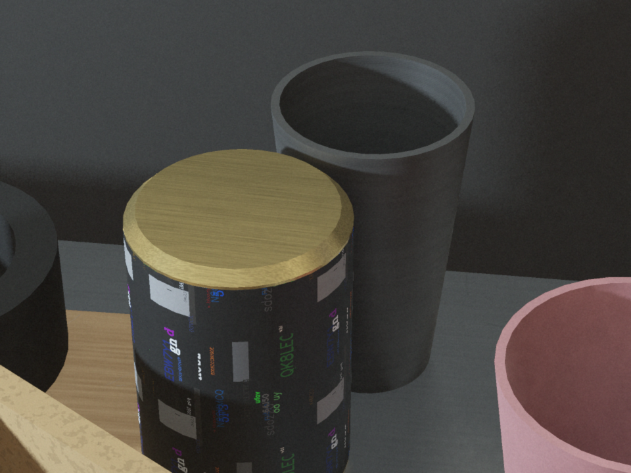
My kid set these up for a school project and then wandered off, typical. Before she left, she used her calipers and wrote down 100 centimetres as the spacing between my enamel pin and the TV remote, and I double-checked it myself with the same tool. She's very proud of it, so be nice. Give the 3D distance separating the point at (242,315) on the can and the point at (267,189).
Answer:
~4.9 centimetres.
